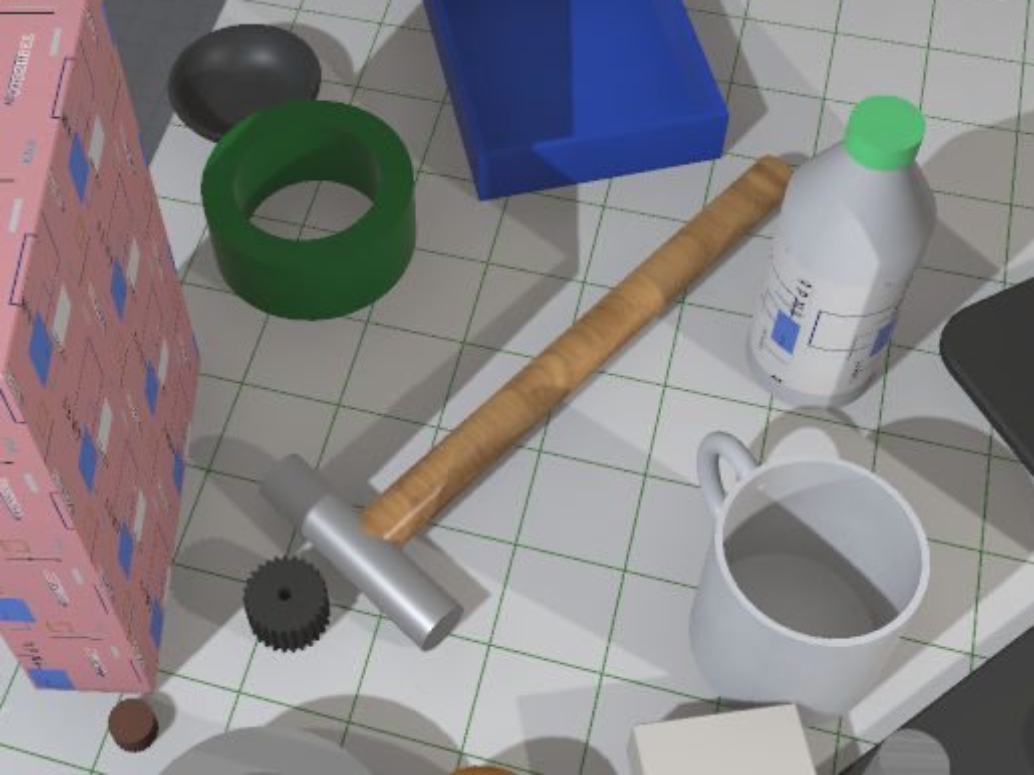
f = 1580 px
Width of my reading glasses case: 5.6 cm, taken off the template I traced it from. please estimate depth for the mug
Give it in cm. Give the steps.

Actual size ~ 9.1 cm
Edge pixels: (706, 565), (913, 614)
Apparent size = sqrt((913 - 706)**2 + (614 - 565)**2) = 213 px
Distance from the camera = focal length * actual size / apparent size = 1580 * 9.1 / 213 = 67.5 cm
